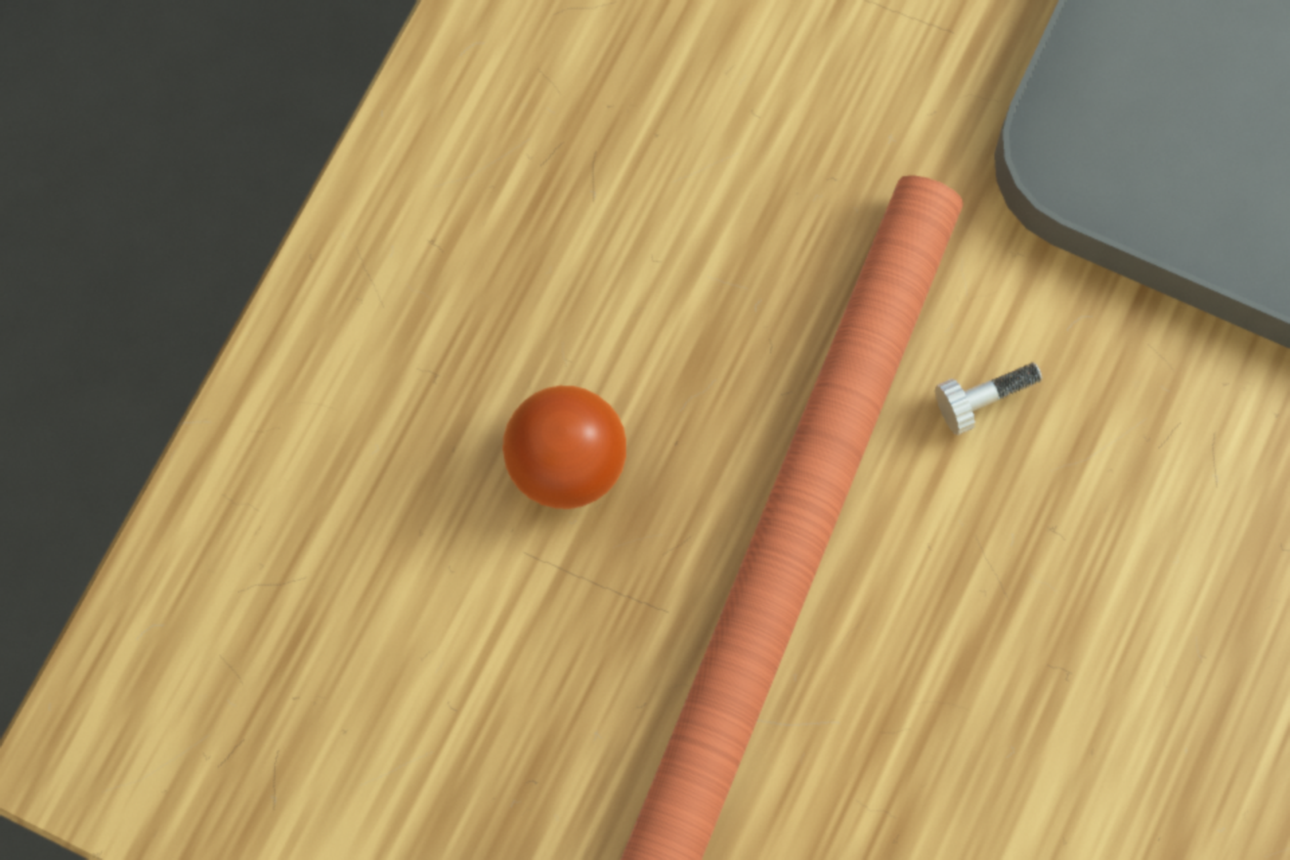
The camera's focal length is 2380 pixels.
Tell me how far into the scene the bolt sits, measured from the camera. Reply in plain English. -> Seen from the camera, the bolt lies at a depth of 836 mm.
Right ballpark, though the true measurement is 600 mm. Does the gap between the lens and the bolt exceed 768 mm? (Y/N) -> N
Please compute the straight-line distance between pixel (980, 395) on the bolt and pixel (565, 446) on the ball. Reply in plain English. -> Measured point to point, pixel (980, 395) on the bolt and pixel (565, 446) on the ball are 108 mm apart.
